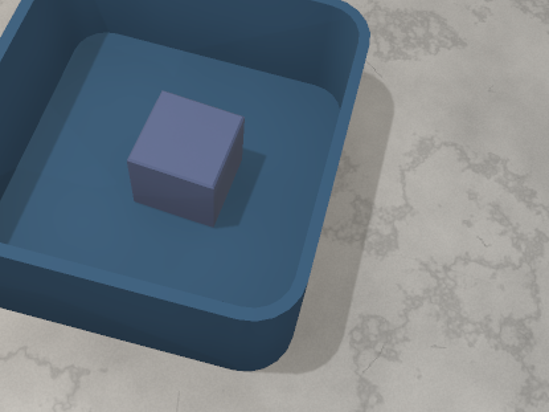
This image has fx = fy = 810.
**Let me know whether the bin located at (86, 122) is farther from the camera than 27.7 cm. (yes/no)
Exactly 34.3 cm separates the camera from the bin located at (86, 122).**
Yes.

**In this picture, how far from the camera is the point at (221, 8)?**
33.2 cm.

